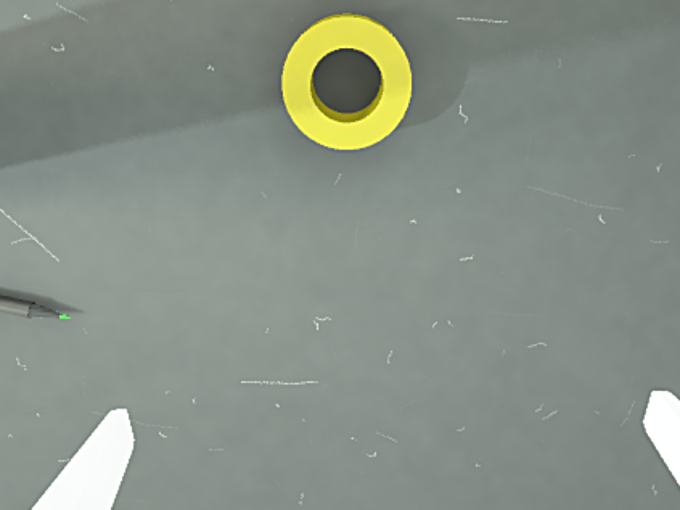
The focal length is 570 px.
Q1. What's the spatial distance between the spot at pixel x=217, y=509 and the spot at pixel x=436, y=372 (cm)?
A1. 18.2

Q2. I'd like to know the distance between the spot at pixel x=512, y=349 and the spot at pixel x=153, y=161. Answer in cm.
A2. 22.2

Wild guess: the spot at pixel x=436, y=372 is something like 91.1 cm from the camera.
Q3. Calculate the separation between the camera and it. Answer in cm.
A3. 34

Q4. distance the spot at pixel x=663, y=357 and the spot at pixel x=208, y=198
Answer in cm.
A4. 27.3

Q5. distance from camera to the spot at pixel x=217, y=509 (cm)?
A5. 39.4

